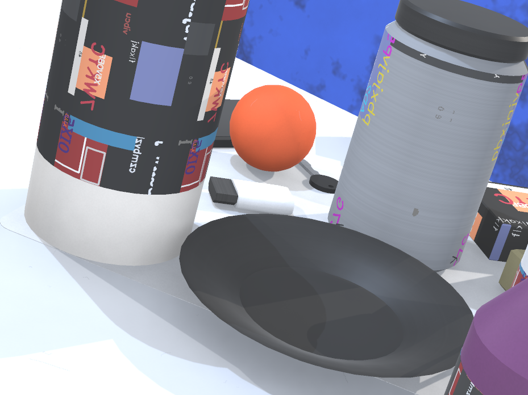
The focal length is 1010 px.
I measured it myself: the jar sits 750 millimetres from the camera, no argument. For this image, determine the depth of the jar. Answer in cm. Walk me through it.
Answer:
Distance = 75.0 cm, as given
Answer: 75.0 cm
